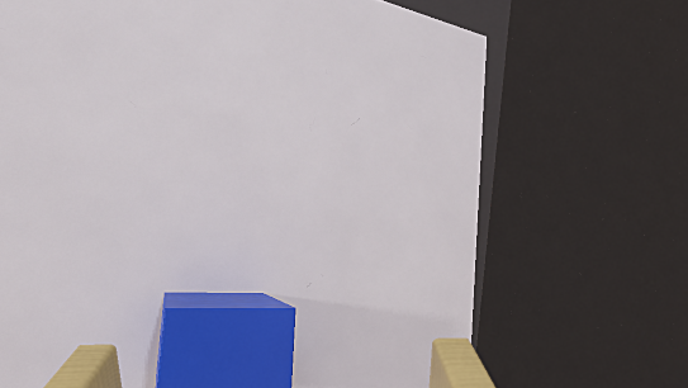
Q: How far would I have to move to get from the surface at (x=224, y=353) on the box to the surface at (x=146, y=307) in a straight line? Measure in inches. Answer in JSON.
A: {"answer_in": 3.6}
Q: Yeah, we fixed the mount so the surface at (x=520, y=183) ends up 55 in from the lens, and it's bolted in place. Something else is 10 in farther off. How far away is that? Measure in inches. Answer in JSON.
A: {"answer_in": 65}
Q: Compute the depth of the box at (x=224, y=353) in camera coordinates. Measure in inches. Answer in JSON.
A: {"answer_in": 8.4}
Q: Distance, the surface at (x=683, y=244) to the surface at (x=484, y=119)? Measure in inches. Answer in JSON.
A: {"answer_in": 67.6}
